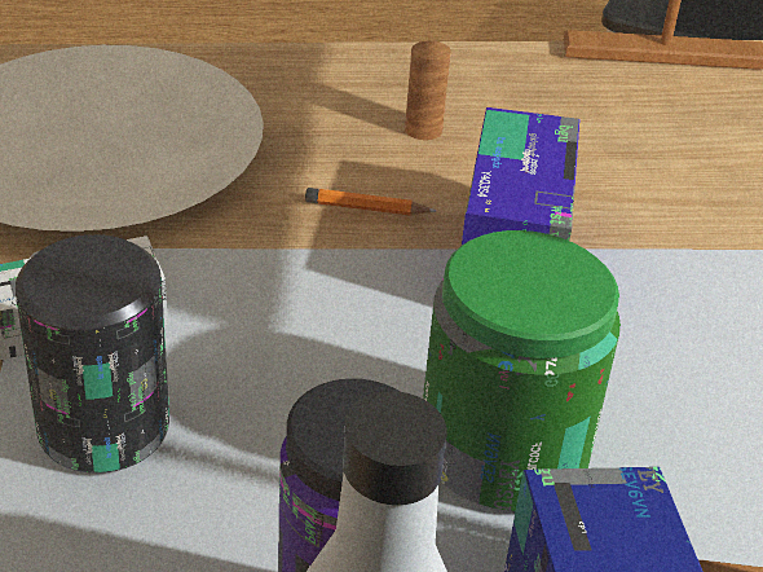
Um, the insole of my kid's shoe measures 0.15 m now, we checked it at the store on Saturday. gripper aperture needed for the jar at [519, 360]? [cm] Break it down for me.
Depth ≈ 58.3 cm
Endpoints: (428, 349), (605, 390)
Apparent size = √((605 - 428)² + (390 - 349)²) = 182 px
Focal length ≈ 1200 px
True size = depth · apparent size / focal length = 58.3 · 182 / 1200 = 8.8 cm
